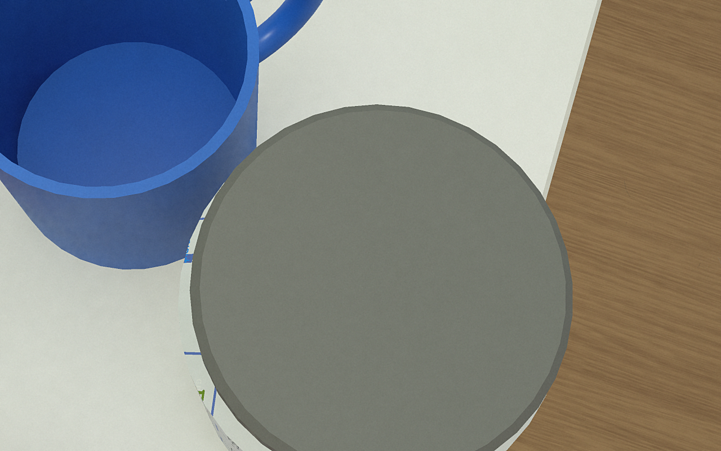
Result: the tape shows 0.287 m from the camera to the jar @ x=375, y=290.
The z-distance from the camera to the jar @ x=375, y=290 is 0.287 m.
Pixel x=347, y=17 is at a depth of 0.512 m.
